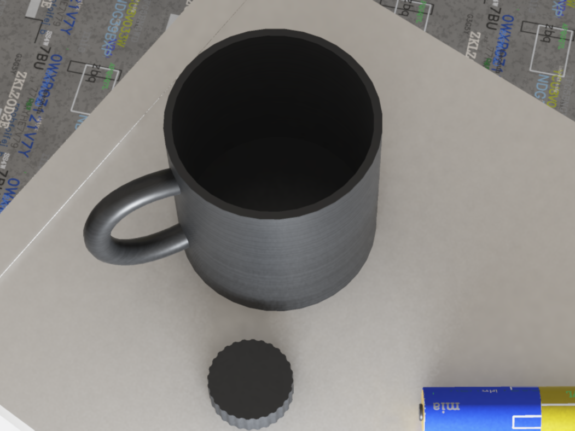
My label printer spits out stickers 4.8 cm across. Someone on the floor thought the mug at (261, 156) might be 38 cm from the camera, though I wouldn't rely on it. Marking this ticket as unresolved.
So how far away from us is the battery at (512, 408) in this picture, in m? 0.613 metres
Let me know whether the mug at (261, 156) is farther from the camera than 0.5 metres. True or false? true
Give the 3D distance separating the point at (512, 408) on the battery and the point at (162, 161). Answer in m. 0.173 metres
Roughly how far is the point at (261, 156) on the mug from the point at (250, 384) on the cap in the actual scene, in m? 0.1 metres
